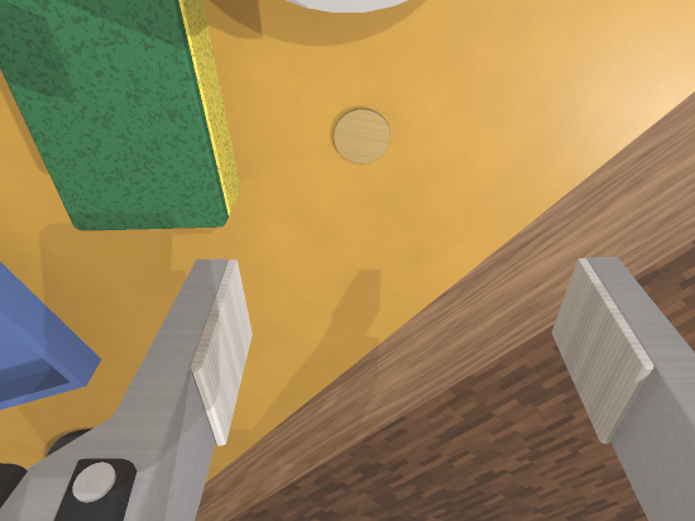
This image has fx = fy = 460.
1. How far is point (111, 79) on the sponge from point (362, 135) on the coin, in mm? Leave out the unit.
91
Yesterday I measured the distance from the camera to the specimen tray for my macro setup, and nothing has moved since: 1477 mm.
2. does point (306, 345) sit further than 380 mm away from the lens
no
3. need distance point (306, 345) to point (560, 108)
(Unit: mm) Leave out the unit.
176
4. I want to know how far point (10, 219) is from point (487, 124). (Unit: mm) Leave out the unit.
219
